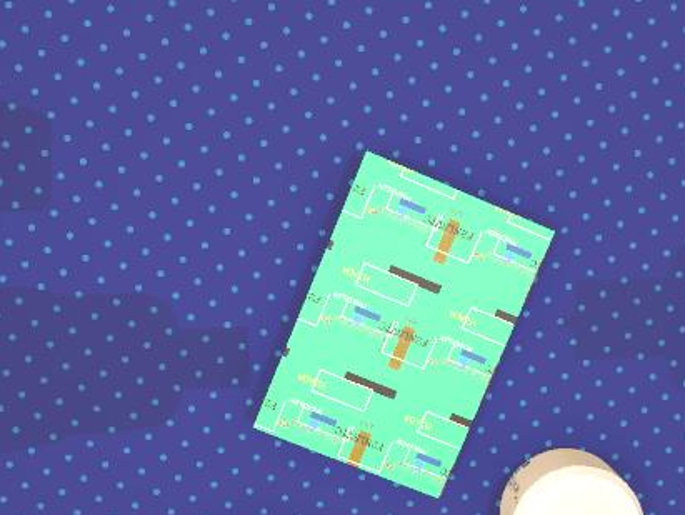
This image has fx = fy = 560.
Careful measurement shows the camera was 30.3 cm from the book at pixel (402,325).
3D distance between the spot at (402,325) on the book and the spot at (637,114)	18.2 cm
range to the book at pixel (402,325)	30.3 cm
